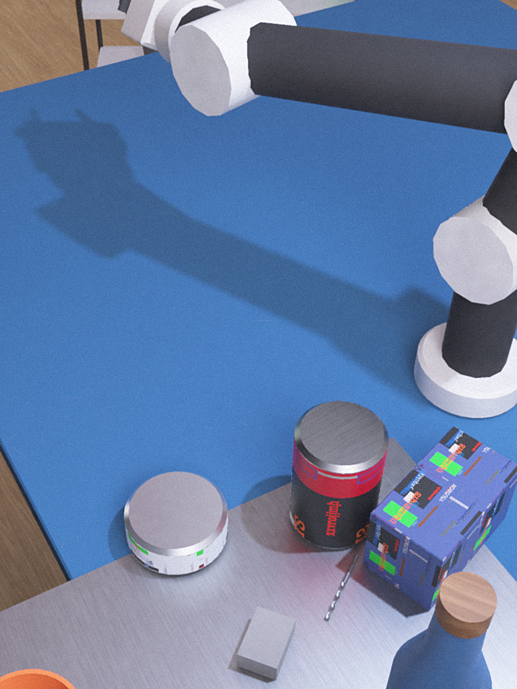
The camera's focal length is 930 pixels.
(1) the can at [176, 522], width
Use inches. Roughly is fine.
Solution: 3
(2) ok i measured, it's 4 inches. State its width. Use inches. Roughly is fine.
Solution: 4
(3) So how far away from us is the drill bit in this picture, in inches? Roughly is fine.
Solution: 36
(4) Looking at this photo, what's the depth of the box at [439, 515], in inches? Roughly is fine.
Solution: 35
